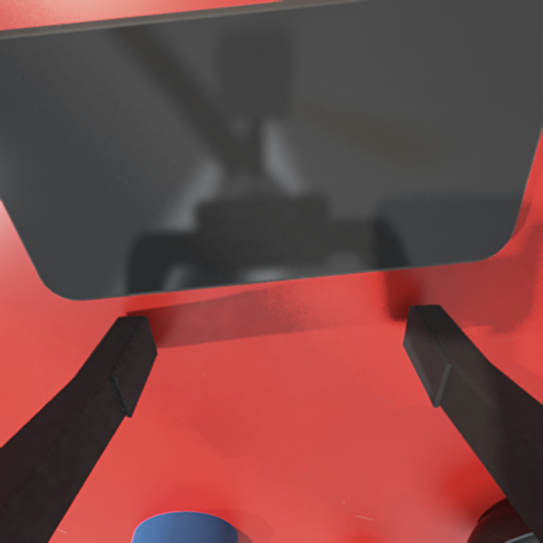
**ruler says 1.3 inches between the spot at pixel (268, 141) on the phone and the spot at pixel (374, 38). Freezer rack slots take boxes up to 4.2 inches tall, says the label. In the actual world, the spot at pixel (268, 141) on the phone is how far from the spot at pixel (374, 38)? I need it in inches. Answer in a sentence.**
I get 1.3 inches.

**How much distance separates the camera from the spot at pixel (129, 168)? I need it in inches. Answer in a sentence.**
That's 3.4 inches.

